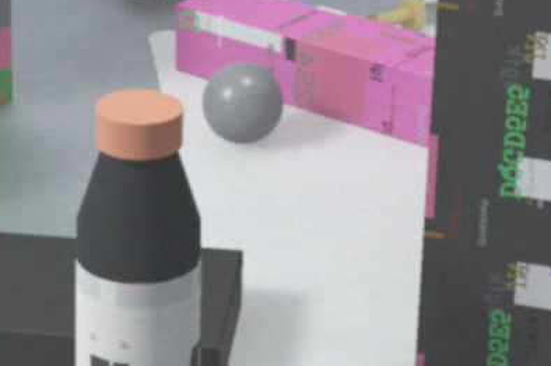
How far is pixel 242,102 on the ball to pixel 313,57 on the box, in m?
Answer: 0.065
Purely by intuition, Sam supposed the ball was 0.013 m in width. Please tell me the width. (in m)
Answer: 0.038
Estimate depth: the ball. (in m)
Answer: 1.01
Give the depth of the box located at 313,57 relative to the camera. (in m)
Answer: 1.059
